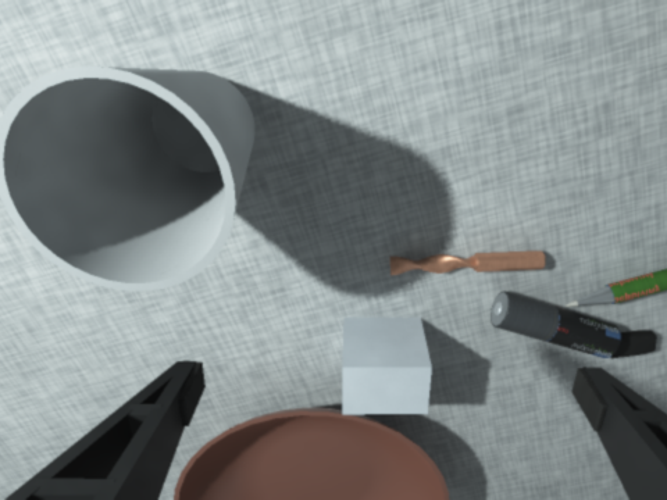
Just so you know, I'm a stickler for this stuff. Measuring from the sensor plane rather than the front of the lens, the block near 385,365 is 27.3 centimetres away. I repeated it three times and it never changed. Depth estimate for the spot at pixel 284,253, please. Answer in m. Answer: about 0.3 meters
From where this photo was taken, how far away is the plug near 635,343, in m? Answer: about 0.309 meters
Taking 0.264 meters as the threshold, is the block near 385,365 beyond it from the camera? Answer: yep
